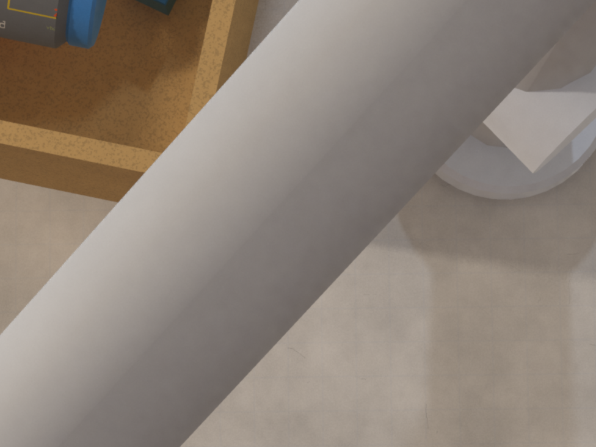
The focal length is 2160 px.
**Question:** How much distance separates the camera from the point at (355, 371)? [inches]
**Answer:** roughly 53 inches

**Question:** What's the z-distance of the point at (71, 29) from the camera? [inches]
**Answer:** roughly 47.2 inches

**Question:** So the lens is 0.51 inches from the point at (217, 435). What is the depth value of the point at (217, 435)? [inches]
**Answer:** 0.51 inches can't be right. It looks like about 52.9 inches.

